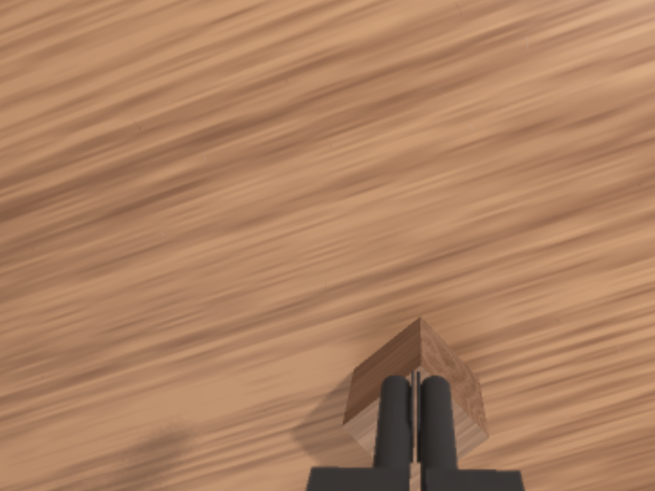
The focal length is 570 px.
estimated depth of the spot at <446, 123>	0.27 m.
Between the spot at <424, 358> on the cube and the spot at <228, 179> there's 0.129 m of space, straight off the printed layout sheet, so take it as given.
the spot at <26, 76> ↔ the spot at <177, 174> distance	0.085 m.
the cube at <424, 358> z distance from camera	0.265 m.
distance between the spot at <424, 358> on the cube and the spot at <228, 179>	0.129 m.
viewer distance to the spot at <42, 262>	0.322 m.
